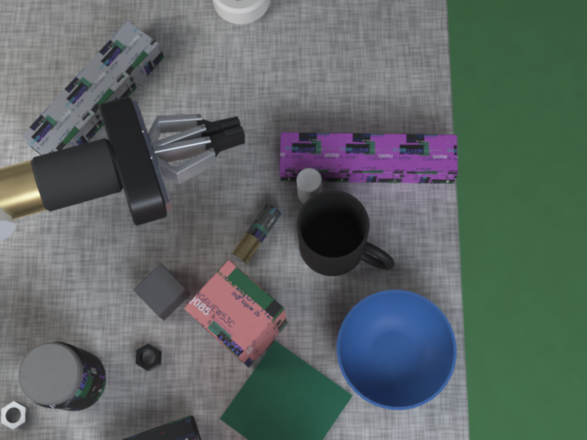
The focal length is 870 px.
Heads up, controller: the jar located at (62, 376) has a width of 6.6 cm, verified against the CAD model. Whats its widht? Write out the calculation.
True size ≈ 6.6 cm (your figure)
Answer: 6.6 cm
